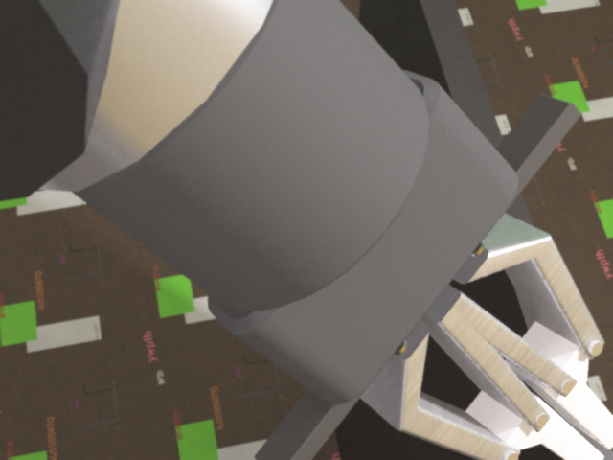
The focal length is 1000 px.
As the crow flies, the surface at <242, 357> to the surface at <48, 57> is 59.5 inches.
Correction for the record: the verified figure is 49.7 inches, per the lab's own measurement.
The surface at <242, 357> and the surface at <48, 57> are 49.7 inches apart.
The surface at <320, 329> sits 8.3 inches from the camera.
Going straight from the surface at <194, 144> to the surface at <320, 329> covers 2.4 inches.
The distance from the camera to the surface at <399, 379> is 9.1 inches.
